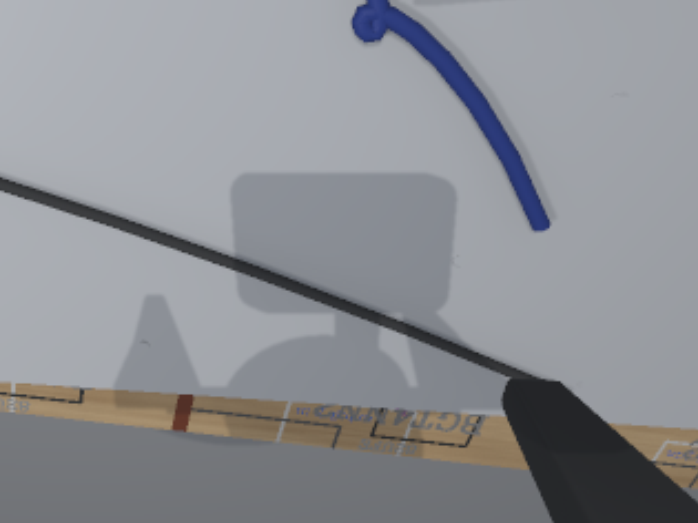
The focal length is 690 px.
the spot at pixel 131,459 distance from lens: 138.7 cm.
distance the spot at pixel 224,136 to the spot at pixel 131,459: 132.6 cm.
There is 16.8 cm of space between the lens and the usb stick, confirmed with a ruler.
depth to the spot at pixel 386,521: 162.2 cm.
